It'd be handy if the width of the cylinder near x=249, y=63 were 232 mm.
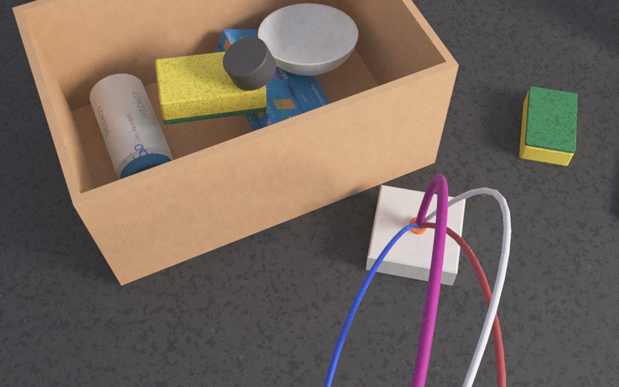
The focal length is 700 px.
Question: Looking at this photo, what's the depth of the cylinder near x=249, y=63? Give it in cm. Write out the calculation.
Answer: Actual size ≈ 4.9 cm
Endpoints: (229, 77), (269, 50)
Size in pixels = sqrt((269 - 229)^2 + (77 - 50)^2) = 48 px
Distance from the camera = focal length * actual size / size in pixels = 700 * 4.9 / 48 = 71.5 cm
